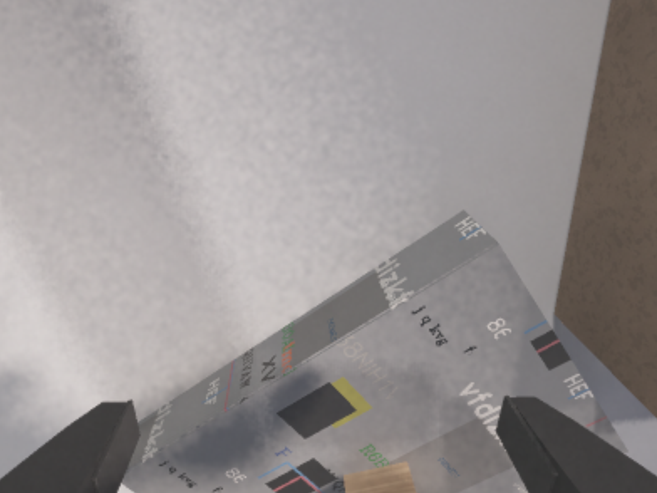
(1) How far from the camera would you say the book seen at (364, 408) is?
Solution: 202 millimeters
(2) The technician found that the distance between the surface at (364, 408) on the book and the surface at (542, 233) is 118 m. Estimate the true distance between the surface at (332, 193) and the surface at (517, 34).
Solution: 94 millimeters
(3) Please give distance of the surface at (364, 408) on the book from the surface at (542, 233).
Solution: I think there's been a mix-up: it looks like 118 millimeters, not 118 m.
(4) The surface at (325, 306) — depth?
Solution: 212 millimeters
